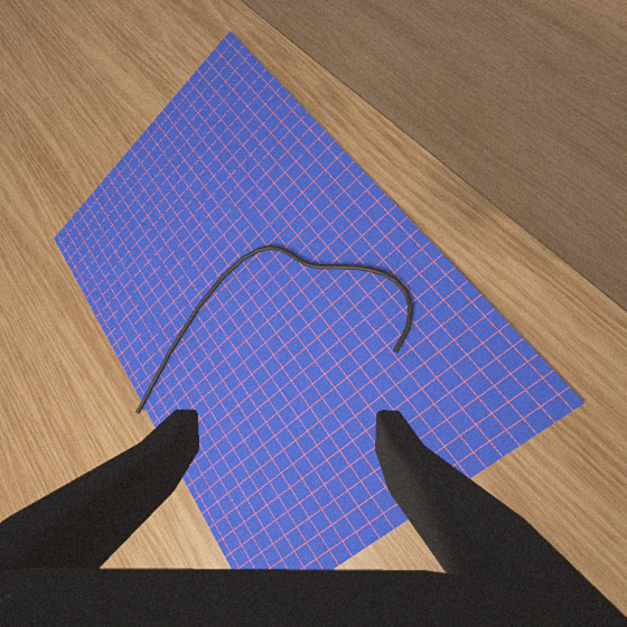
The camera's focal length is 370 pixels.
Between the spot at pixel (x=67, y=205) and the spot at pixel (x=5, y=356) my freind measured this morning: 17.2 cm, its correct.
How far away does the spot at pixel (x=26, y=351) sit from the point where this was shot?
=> About 37.7 cm
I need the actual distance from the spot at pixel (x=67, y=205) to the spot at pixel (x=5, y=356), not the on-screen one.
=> 17.2 cm
